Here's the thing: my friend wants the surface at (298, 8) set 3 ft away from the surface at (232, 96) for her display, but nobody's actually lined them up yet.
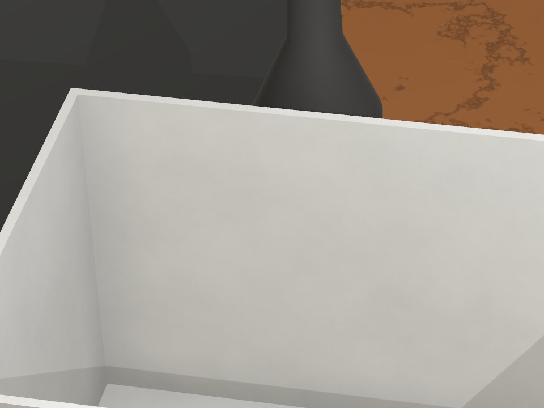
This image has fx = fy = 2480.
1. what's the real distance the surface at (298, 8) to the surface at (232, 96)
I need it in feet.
1.8
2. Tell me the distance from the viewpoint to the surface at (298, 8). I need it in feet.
4.5
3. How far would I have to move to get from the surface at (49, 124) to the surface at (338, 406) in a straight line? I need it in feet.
1.5
